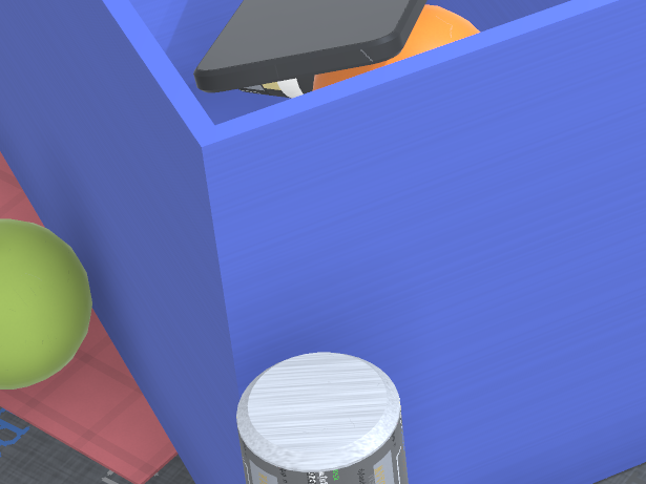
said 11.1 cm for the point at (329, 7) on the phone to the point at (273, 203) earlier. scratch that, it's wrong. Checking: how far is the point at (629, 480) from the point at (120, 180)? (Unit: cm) Between the point at (629, 480) and the point at (120, 180), the distance is 22.2 cm.
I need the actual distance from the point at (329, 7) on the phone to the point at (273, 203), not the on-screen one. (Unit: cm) A string stretched from the point at (329, 7) on the phone to the point at (273, 203) would measure 13.4 cm.
